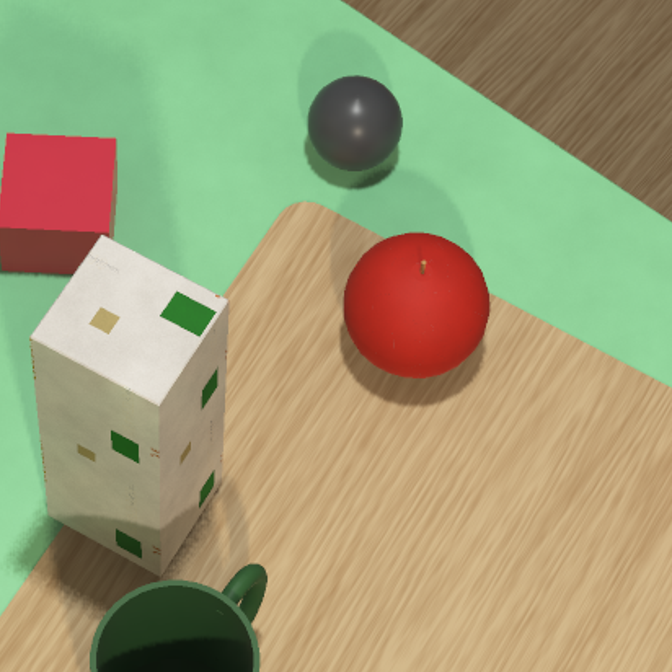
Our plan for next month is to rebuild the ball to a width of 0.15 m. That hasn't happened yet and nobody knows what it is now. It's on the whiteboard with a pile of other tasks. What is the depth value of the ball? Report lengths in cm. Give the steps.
True span ≈ 5.2 cm
Opposite edges: (321, 156), (387, 90)
Span in pixels = √((387 - 321)² + (156 - 90)²) = 93 px
Focal length ≈ 2520 px
Depth = focal length · true span / span in pixels = 2520 · 5.2 / 93 = 140.9 cm
